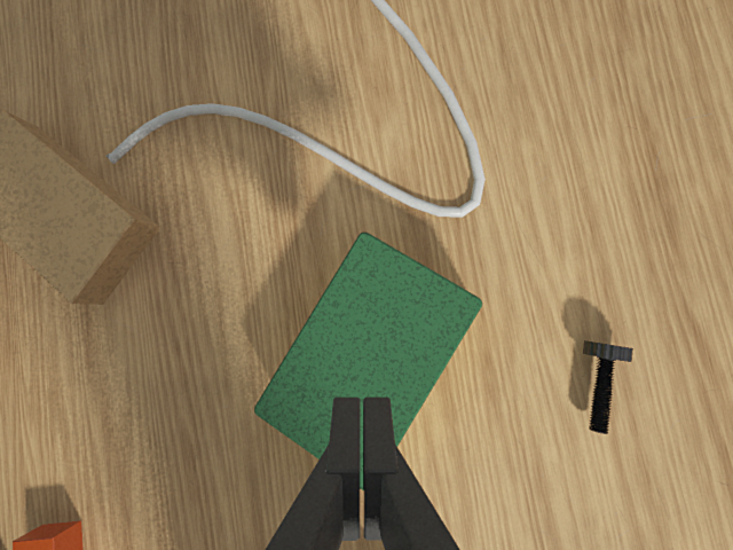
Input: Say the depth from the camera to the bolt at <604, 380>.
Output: 183 millimetres.
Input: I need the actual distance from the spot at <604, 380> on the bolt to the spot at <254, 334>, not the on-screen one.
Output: 170 millimetres.
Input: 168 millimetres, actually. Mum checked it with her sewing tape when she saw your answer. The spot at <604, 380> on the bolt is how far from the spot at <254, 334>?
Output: 168 millimetres.
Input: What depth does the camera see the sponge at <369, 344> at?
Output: 175 millimetres.
